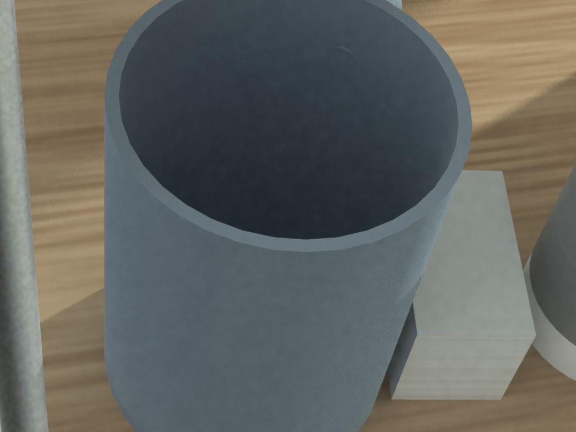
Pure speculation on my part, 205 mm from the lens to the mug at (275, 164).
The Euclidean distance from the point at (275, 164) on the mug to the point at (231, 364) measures 79 mm.
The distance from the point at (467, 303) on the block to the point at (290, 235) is 63 mm.
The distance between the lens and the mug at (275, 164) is 344 mm.
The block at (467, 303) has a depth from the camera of 330 mm.
